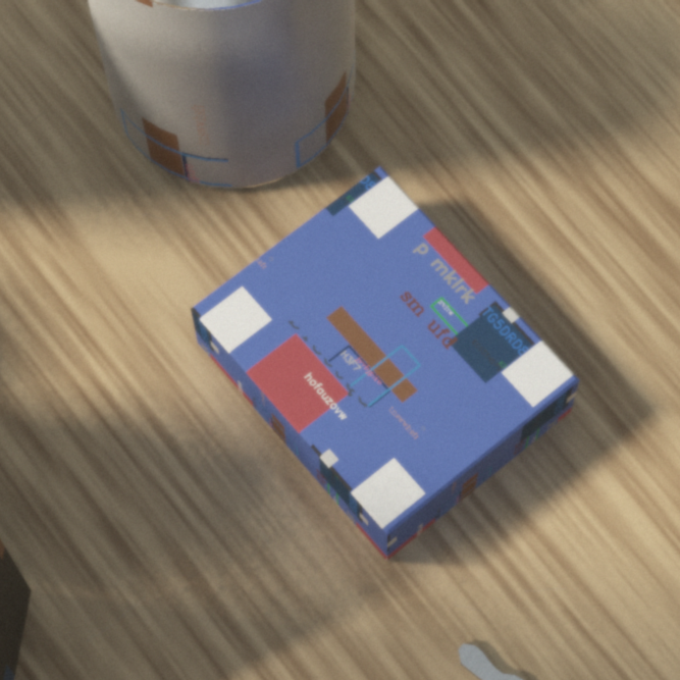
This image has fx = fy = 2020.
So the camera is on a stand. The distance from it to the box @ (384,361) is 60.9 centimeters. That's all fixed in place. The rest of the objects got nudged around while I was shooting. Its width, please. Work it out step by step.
Depth: about 60.9 cm (your figure)
Edge pixels: (282, 239), (489, 477)
Apparent size = sqrt((489 - 282)^2 + (477 - 239)^2) = 315 px
Physical size = depth * apparent size / focal length = 60.9 * 315 / 2020 = 9.5 cm
